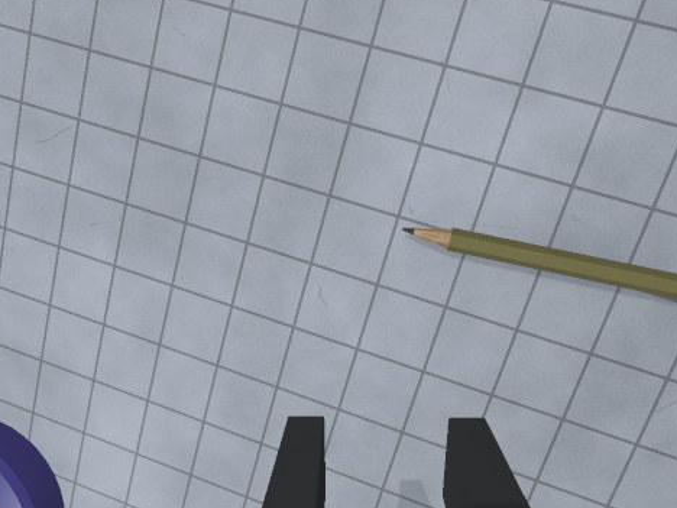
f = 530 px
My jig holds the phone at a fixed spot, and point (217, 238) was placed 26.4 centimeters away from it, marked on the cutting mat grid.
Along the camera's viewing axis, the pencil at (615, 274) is 22.1 centimeters out.
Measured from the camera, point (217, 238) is 26.4 centimeters away.
